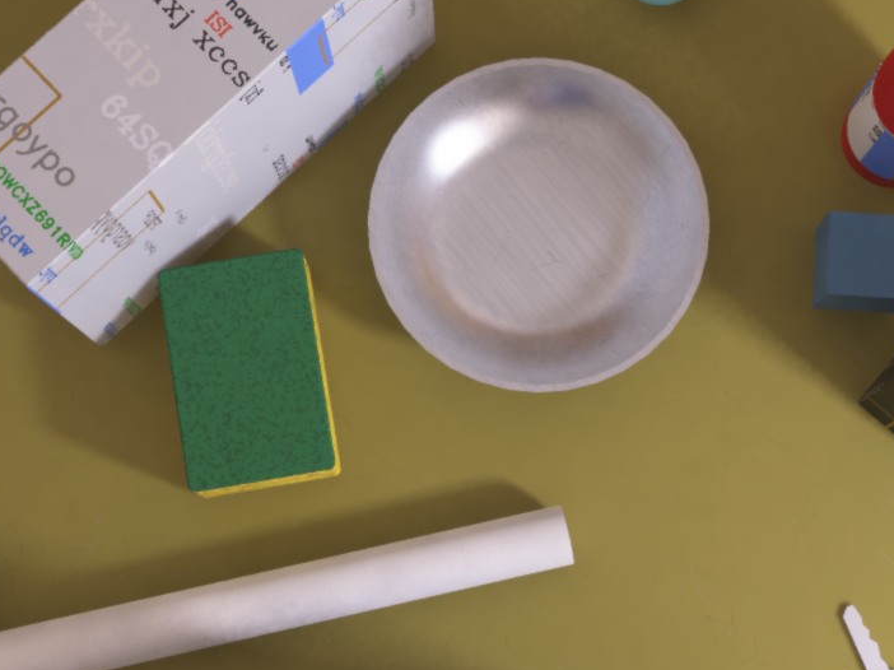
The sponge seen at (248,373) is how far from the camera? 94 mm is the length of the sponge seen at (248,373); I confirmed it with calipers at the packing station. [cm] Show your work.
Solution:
Physical size = 9.4 cm, as given
Opposite edges: (230, 259), (265, 487)
Size in pixels = sqrt((265 - 230)**2 + (487 - 259)**2) = 231 px
Focal length ~ 2000 px
Distance from the camera = focal length * physical size / size in pixels = 2000 * 9.4 / 231 = 81.4 cm
